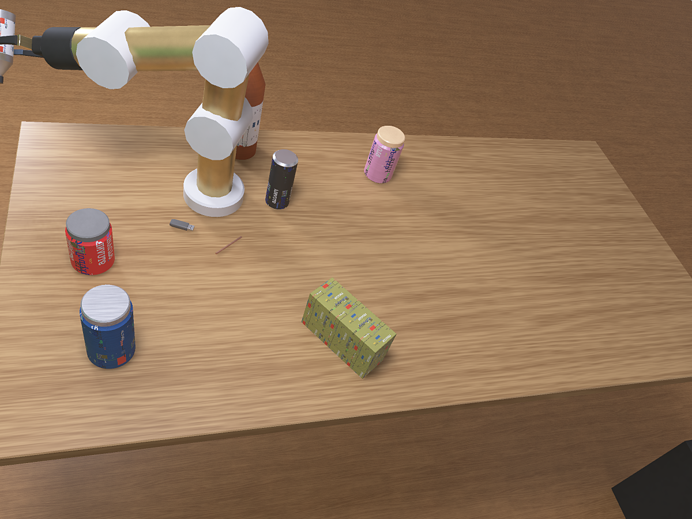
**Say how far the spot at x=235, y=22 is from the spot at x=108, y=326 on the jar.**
53.4 centimeters

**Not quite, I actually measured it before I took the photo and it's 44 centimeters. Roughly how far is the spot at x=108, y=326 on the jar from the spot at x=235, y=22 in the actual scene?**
44 centimeters

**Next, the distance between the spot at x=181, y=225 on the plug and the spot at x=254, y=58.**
31.7 centimeters

